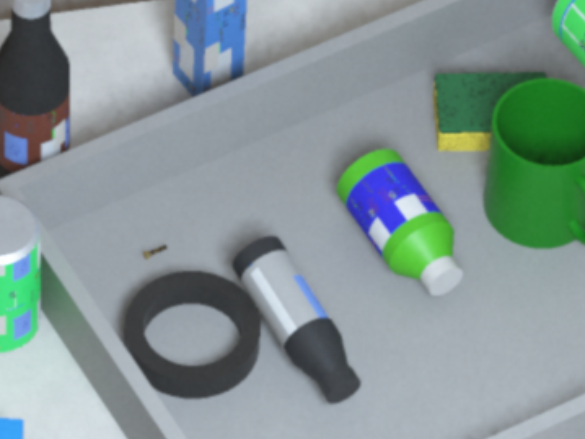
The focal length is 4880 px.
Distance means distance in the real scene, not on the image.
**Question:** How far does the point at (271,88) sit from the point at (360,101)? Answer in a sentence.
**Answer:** I get 0.1 m.

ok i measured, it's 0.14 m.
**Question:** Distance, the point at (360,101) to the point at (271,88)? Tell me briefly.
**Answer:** Straight line: 0.14 m.

